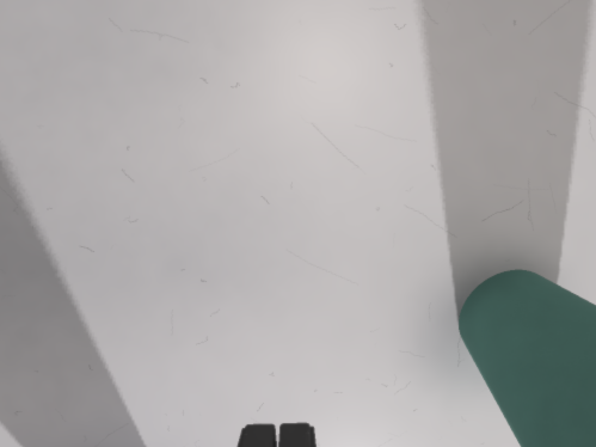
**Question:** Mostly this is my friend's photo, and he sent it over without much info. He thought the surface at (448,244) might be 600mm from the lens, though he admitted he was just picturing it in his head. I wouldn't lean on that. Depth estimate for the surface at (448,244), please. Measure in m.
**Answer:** 0.246 metres

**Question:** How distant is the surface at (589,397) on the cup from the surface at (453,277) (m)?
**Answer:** 0.1 metres

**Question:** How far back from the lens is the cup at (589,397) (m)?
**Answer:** 0.161 metres

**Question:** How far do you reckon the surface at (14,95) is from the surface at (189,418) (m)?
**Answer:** 0.184 metres

